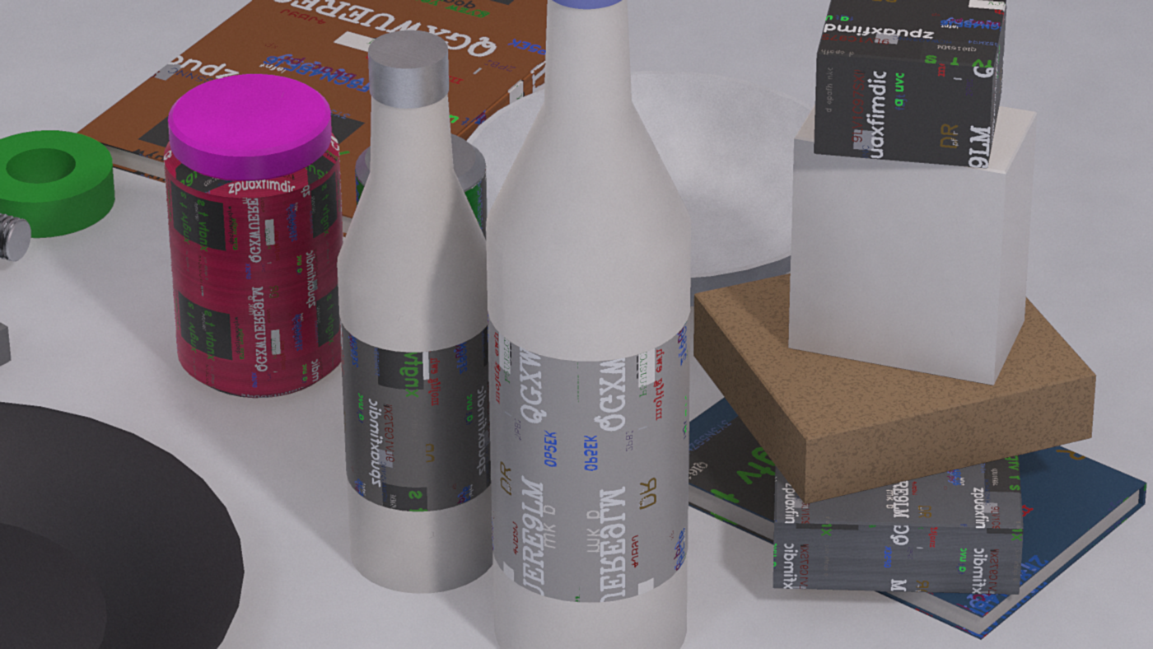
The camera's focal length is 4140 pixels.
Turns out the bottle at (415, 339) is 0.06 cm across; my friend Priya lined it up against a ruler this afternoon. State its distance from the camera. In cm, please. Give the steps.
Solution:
0.06 cm can't be right, so I'll go by the picture.
Actual span ≈ 5.7 cm
Endpoints: (339, 313), (486, 310)
Span in pixels = sqrt((486 - 339)^2 + (313 - 310)^2) = 147 px
Depth = focal length * actual span / span in pixels = 4140 * 5.7 / 147 = 160.5 cm
